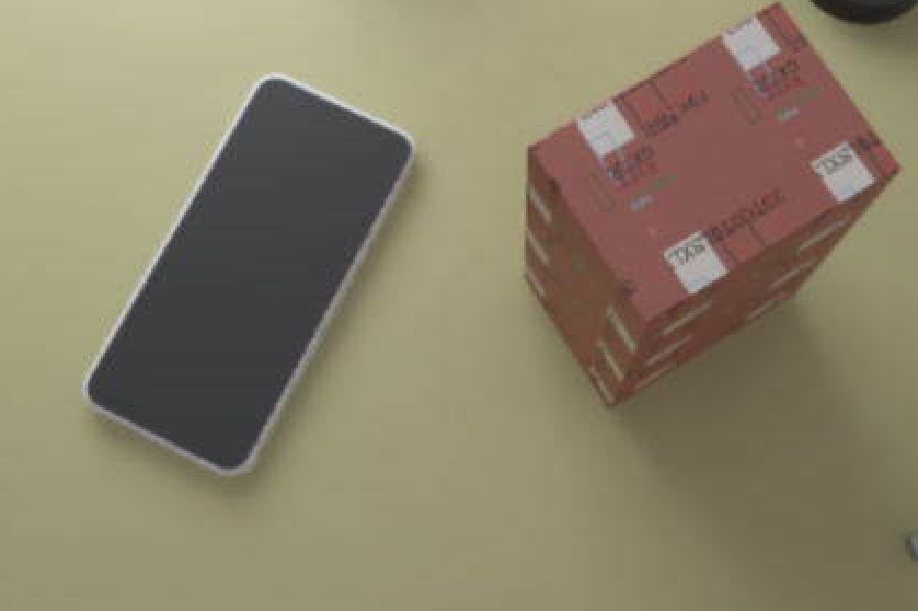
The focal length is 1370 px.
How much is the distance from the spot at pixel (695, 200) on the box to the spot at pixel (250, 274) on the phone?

Just about 22.4 centimeters.

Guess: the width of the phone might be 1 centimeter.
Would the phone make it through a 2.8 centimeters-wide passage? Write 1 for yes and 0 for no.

0

